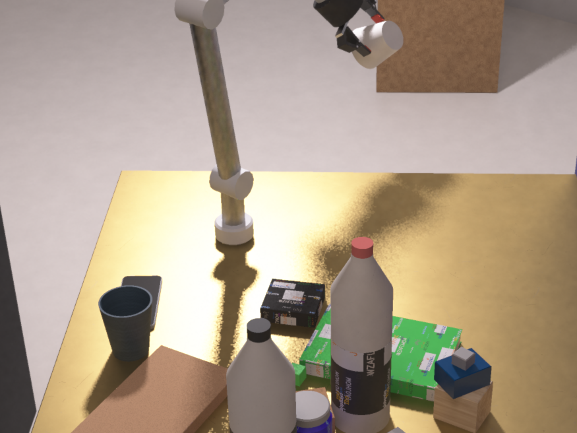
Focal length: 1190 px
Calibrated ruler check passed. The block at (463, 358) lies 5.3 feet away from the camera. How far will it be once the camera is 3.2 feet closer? 2.1 feet
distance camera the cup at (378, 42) about 7.3 feet
